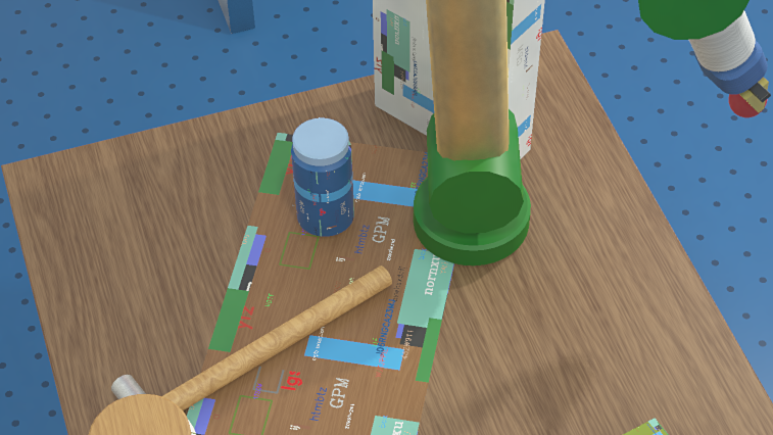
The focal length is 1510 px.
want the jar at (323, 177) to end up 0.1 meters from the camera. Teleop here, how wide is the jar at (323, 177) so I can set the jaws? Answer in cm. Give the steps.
Distance ≈ 167.9 cm
Edge pixels: (294, 180), (351, 174)
Size in pixels = √((351 - 294)² + (180 - 174)²) = 57 px
Physical size = distance · size in pixels / focal length = 167.9 · 57 / 1510 = 6.3 cm
